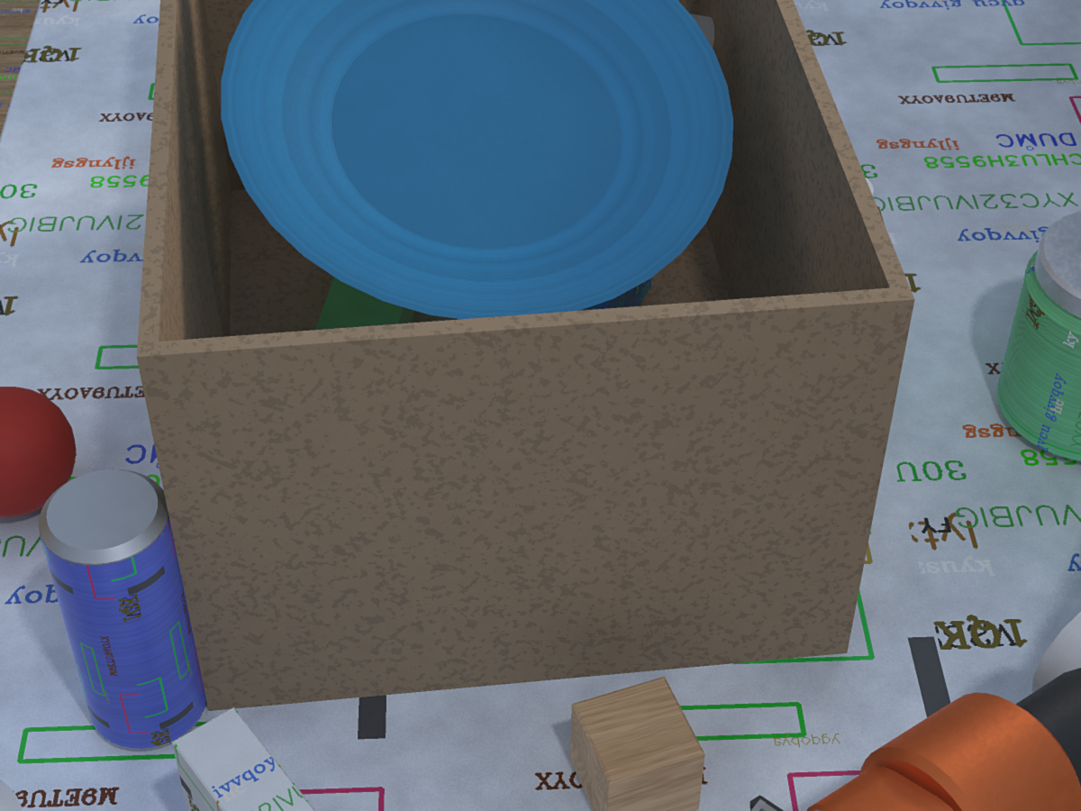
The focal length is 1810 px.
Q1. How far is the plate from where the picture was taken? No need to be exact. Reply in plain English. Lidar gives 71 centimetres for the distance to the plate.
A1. It's 71 centimetres.

